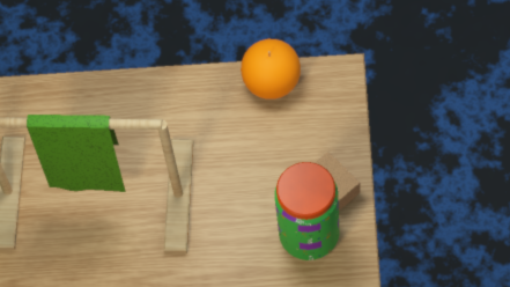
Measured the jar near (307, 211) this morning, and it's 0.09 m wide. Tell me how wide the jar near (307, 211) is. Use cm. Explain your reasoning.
True size = 9.0 cm, as given
Answer: 9.0 cm
